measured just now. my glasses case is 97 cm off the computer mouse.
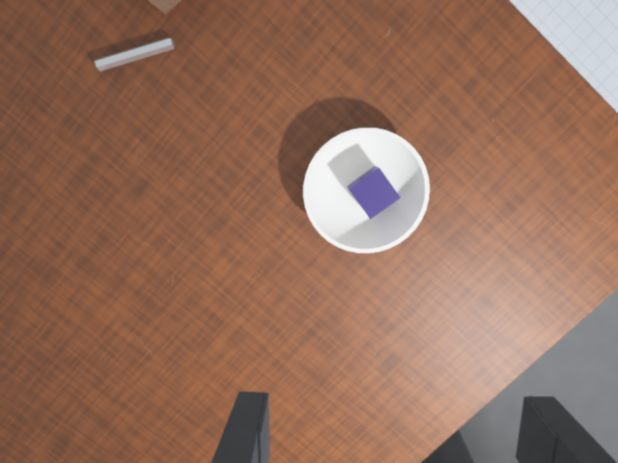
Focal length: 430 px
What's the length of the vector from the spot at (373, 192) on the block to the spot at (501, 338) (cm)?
19 cm
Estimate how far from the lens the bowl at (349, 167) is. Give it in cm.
37 cm
